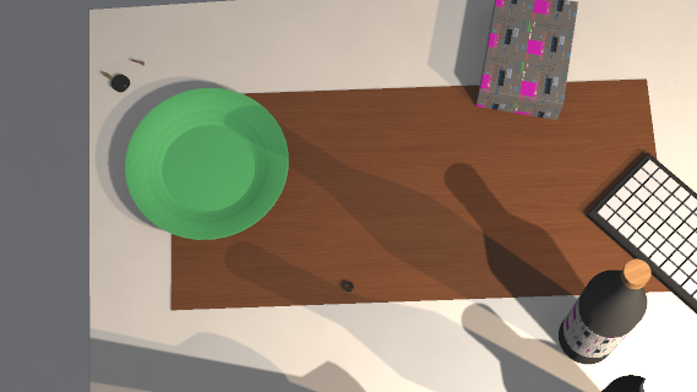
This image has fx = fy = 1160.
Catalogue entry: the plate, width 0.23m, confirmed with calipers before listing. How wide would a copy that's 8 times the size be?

That would be 1.84m.

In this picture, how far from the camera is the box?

1.65m.

